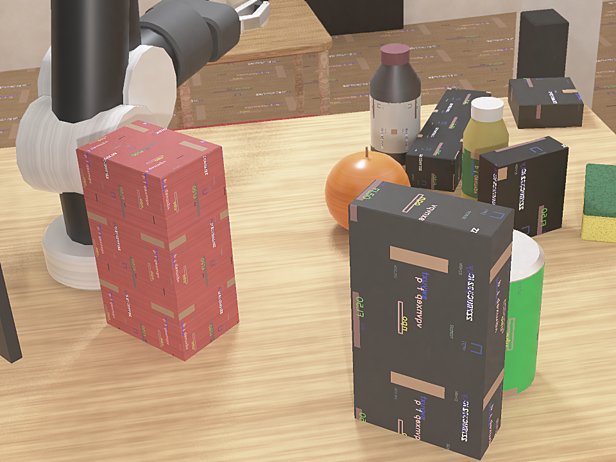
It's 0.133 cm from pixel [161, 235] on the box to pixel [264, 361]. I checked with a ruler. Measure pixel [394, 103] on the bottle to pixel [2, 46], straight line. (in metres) It comes to 3.144 meters.
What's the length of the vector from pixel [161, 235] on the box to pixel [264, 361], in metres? 0.133 cm can't be right. It looks like about 0.133 meters.
